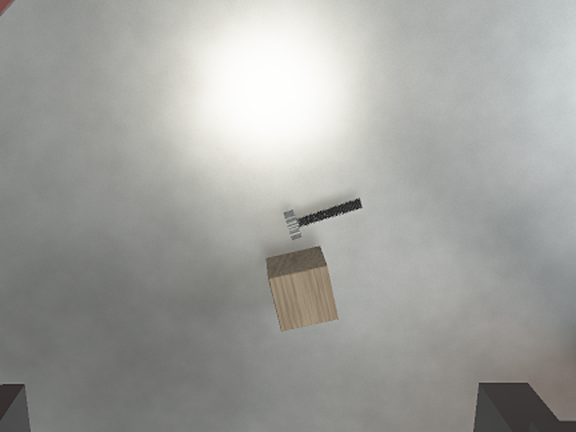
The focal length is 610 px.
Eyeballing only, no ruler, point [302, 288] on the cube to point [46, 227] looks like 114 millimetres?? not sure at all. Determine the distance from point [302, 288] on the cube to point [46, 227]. 178 millimetres.
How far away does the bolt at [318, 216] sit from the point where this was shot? 403 millimetres.
